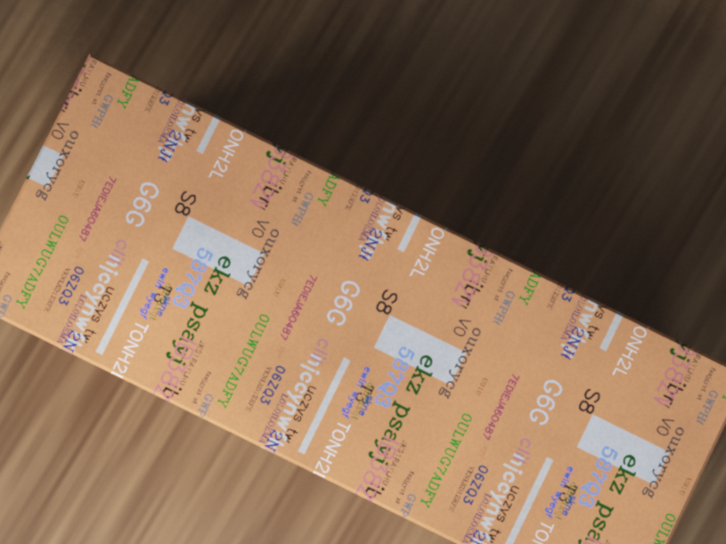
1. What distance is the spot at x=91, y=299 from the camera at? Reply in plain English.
About 42.7 centimetres.
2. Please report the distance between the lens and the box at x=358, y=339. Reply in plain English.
Looks like 42.6 centimetres.
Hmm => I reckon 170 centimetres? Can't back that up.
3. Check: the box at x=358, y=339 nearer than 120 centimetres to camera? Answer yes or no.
yes
